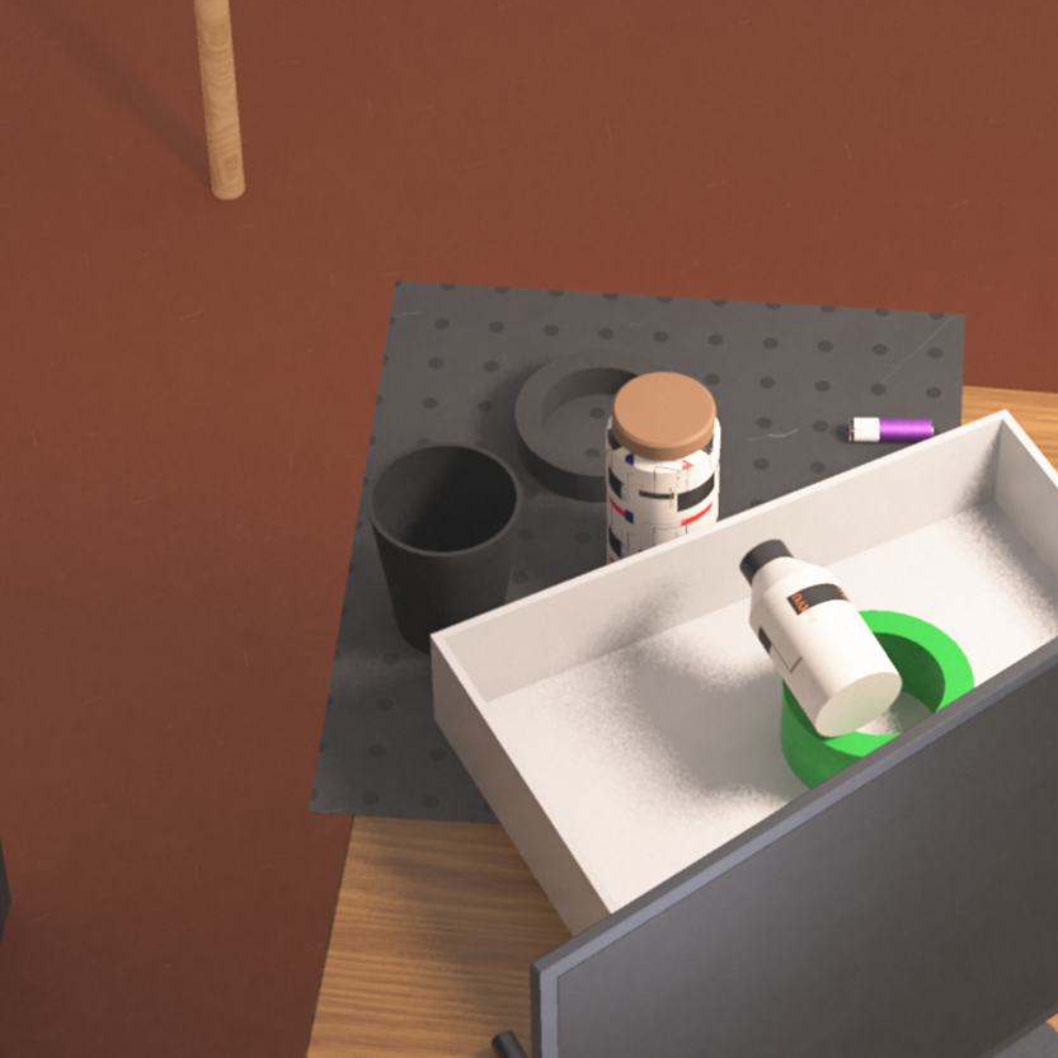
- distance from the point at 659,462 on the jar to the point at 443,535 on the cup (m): 0.16
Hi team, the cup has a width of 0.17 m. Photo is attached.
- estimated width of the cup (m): 0.17
